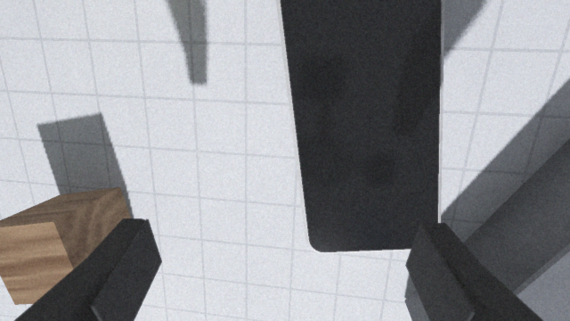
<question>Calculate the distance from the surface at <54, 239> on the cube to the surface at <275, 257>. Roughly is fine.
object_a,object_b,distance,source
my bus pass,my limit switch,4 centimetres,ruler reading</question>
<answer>11 centimetres</answer>
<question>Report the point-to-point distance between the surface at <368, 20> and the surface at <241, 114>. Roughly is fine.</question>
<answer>7 centimetres</answer>
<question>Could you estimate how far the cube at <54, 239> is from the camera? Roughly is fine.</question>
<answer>13 centimetres</answer>
